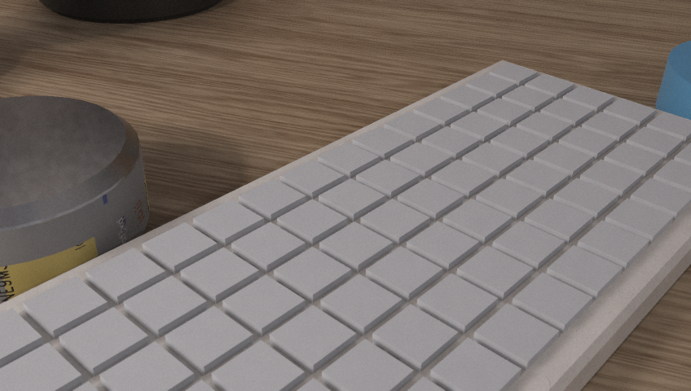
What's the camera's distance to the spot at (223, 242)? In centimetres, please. 22.8
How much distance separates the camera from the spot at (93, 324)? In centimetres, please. 19.3
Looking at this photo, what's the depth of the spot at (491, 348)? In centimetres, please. 19.2
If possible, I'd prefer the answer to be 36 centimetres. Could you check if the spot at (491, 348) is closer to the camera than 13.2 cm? no
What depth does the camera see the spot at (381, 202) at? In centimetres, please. 25
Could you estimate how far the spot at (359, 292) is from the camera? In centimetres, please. 20.6
